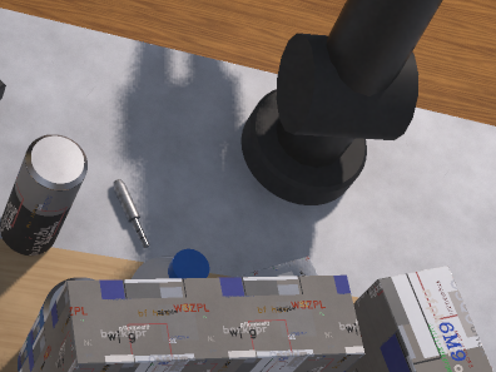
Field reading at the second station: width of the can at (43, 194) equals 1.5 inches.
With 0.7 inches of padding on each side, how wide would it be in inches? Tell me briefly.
That comes to 2.9 inches.
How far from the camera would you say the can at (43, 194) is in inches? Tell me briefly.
The distance from the camera to the can at (43, 194) is 32.4 inches.
